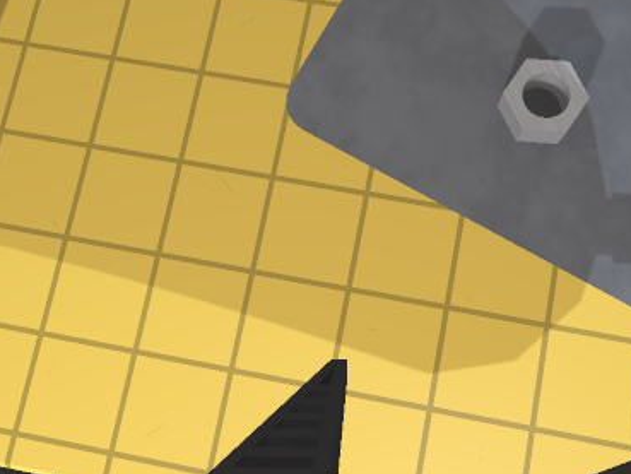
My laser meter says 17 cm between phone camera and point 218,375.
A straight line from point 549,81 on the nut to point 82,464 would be 15.9 cm long.
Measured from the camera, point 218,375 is 17 cm away.
